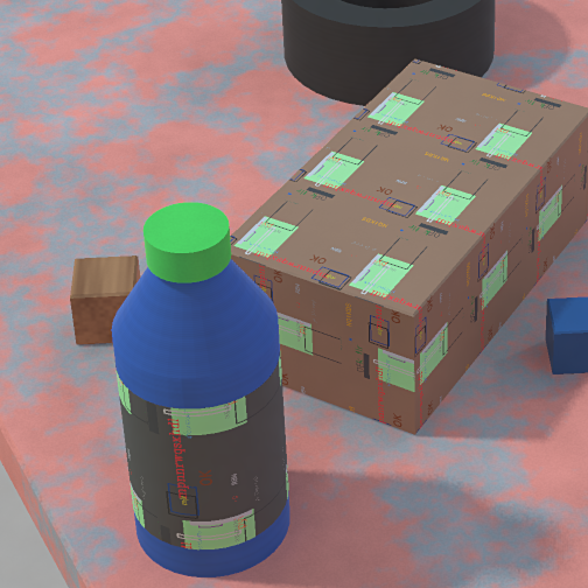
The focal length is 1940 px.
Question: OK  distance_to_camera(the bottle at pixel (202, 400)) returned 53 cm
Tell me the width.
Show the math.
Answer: Depth = 53.0 cm (from the question)
Endpoints: (119, 395), (281, 384)
Apparent size = √((281 − 119)² + (395 − 384)²) = 162 px
Actual size = depth × apparent size / focal length = 53.0 × 162 / 1940 = 4.4 cm
